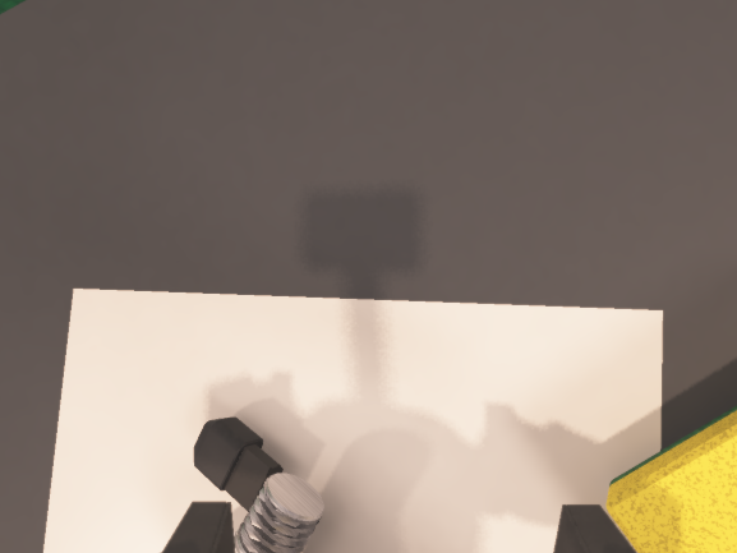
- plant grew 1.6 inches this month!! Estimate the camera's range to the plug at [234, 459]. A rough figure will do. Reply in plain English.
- Measured from the camera, the plug at [234, 459] is 9 inches away.
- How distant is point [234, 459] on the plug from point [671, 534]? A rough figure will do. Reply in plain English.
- The distance from point [234, 459] on the plug to point [671, 534] is 6 inches.
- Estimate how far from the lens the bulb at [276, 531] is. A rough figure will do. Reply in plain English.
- The range from the camera to the bulb at [276, 531] is 8 inches.
